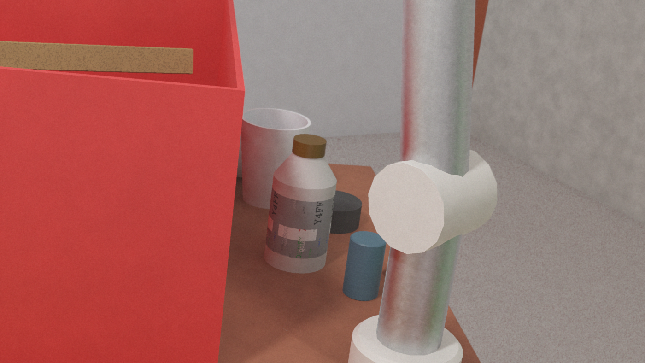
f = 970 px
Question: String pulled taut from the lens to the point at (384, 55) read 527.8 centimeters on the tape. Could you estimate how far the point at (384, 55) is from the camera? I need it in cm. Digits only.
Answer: 527.8

